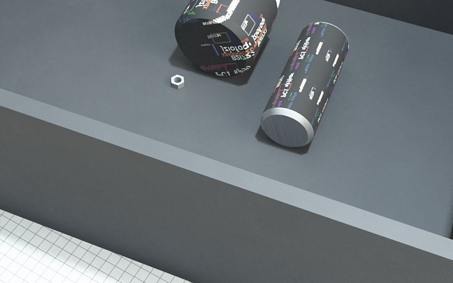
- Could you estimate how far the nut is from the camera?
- In camera coordinates, the nut has a depth of 68.6cm.
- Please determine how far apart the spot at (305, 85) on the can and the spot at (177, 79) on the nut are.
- Going straight from the spot at (305, 85) on the can to the spot at (177, 79) on the nut covers 14.4cm.
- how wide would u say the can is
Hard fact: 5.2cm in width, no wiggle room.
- Edge to edge, the can spans 5.2cm.
